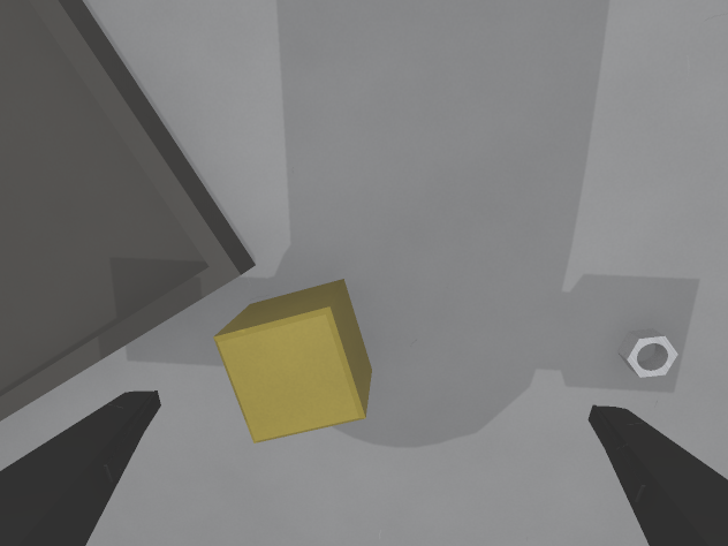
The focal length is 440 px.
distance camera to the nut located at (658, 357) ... 14 cm.
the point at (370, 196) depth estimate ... 14 cm.
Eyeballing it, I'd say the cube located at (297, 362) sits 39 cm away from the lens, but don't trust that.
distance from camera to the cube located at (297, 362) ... 11 cm.
